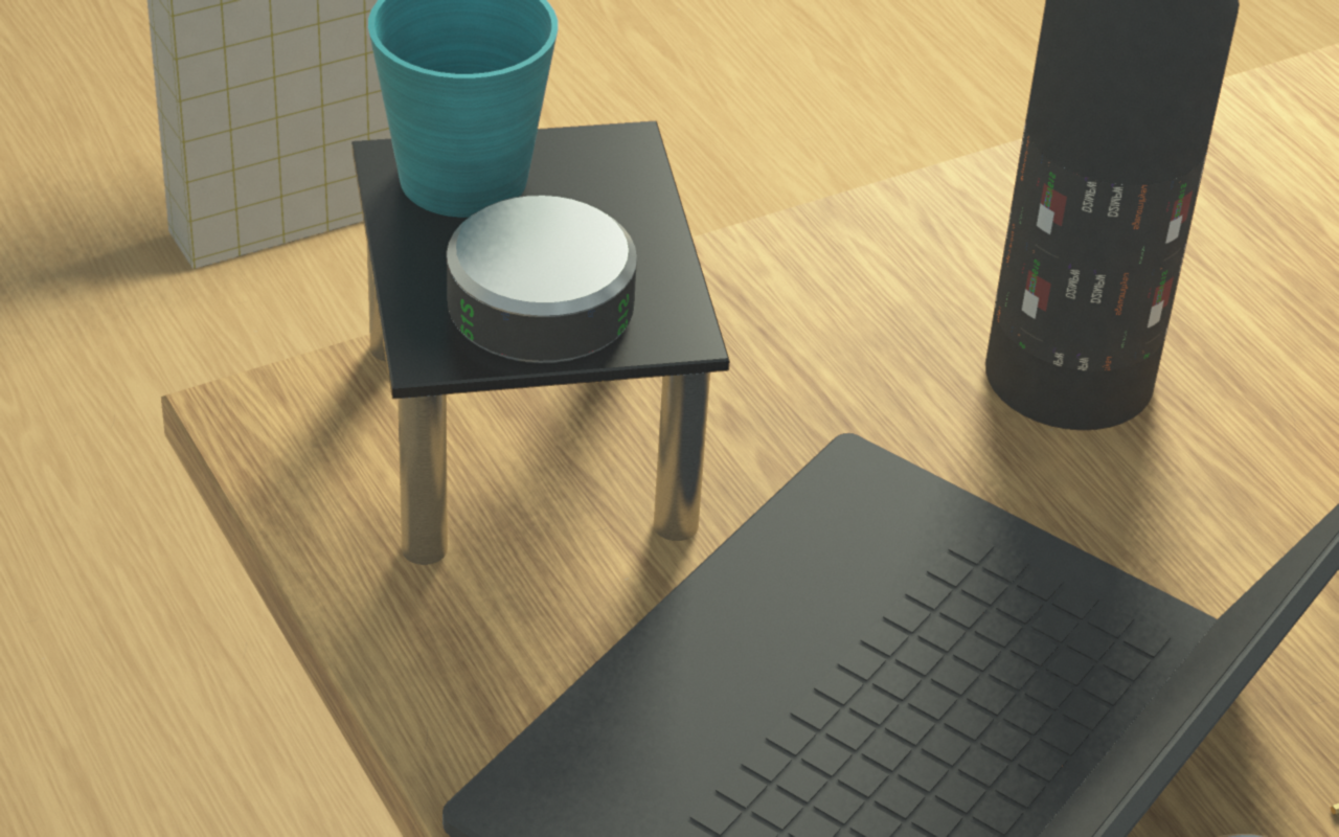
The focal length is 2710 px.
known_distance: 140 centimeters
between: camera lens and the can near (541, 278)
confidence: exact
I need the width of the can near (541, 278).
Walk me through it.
Distance from the camera ≈ 140.0 cm (from the question)
Edges: (447, 279), (635, 279)
Size in the image = 635 - 447 = 188 px
Physical size = distance from the camera × size in the image / focal length = 140.0 × 188 / 2710 = 9.7 cm
